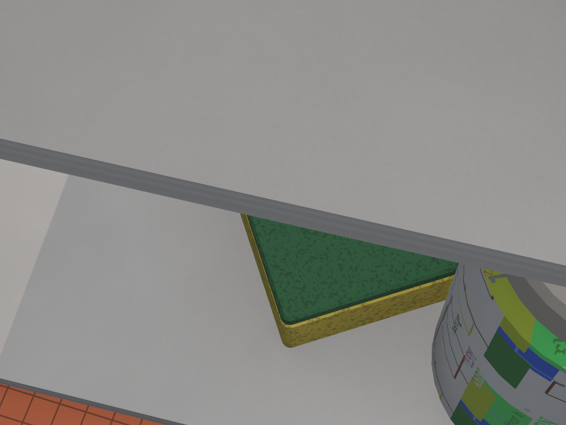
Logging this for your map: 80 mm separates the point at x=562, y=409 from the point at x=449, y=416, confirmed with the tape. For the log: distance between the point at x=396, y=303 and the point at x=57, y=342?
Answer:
118 mm
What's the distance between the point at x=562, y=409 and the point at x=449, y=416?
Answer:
80 mm
